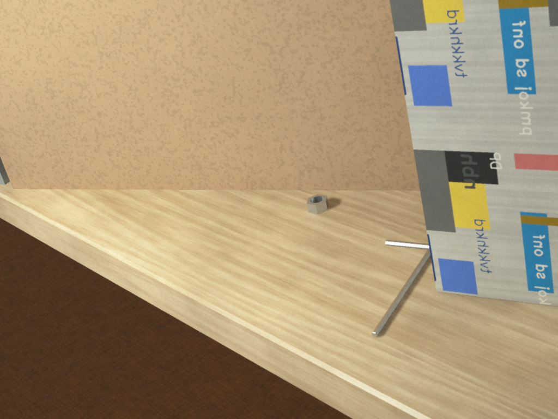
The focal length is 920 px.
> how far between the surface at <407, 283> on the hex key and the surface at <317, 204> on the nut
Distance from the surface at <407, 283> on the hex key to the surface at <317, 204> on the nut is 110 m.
That 110 m doesn't fit this picture. I'd estimate 112 millimeters.
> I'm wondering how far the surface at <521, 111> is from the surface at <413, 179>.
About 183 millimeters
